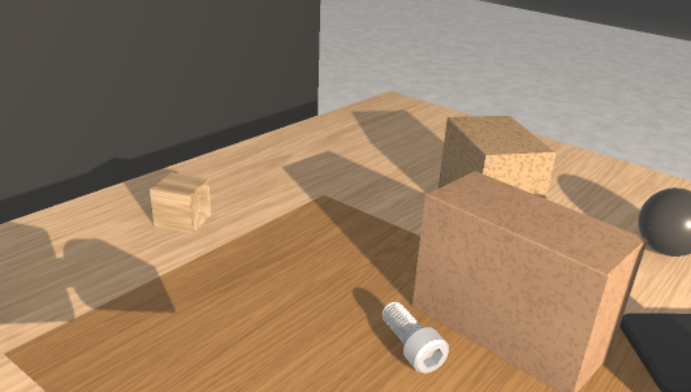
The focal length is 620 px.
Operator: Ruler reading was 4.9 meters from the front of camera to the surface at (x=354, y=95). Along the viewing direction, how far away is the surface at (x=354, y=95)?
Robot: 4.9 meters.
